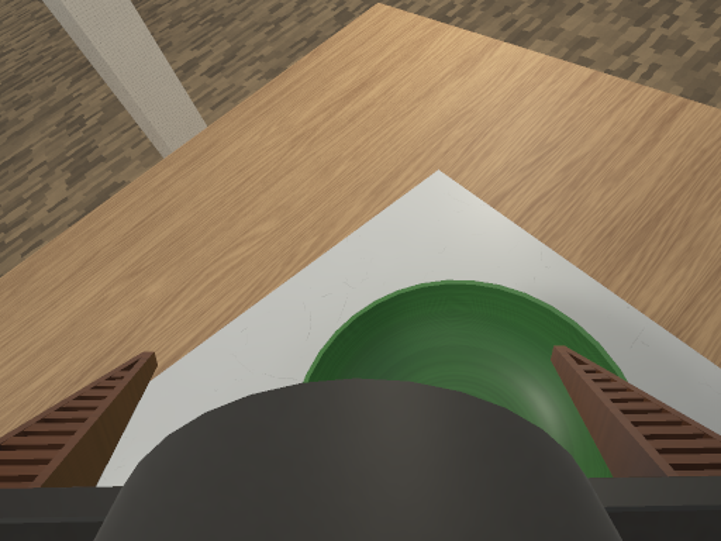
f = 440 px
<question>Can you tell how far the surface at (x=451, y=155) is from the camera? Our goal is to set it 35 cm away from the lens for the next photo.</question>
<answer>42.3 cm</answer>
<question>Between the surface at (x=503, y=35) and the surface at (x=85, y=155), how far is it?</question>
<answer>170.7 cm</answer>
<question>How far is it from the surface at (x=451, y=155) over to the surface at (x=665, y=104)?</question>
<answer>19.7 cm</answer>
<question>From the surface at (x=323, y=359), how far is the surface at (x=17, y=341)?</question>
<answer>32.5 cm</answer>
